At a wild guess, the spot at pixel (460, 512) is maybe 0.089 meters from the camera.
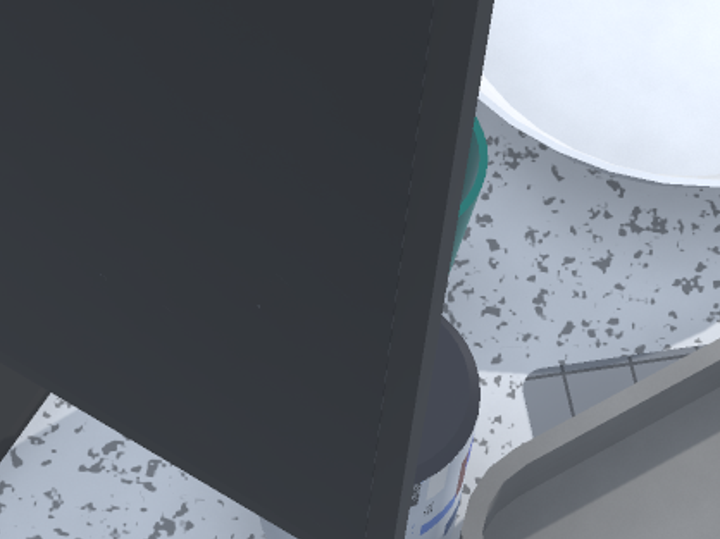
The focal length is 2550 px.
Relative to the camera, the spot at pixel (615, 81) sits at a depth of 1.033 meters.
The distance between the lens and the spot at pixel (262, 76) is 0.552 meters.
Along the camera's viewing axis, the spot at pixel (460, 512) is 0.951 meters out.
